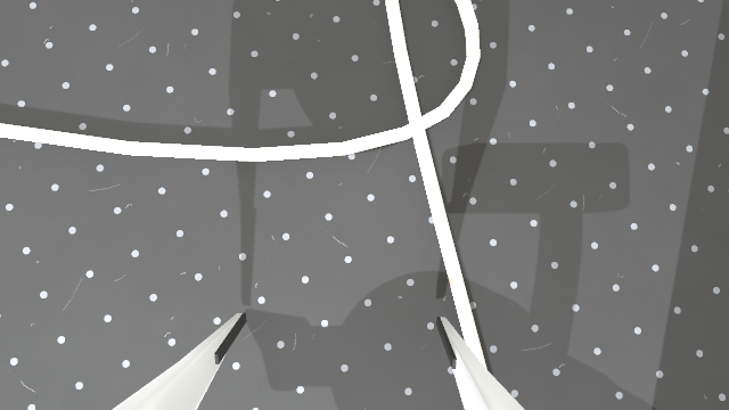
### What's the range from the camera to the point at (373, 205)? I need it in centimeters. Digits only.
14

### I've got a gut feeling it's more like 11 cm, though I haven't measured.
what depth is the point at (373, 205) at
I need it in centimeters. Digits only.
14

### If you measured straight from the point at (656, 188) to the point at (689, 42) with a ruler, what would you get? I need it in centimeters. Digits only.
7.8

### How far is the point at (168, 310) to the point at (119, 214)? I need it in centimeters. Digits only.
5

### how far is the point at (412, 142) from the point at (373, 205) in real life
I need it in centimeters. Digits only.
3.6

